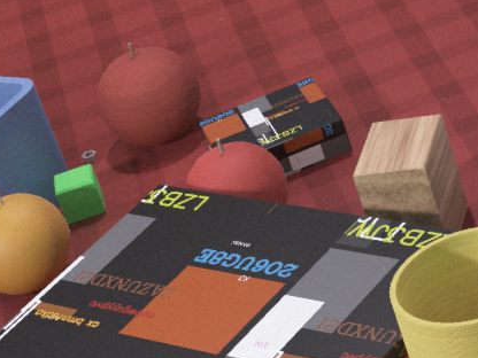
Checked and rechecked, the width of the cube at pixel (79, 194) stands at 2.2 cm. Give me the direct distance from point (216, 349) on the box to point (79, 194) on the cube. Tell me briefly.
It comes to 22.5 cm.
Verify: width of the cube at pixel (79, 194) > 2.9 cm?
no
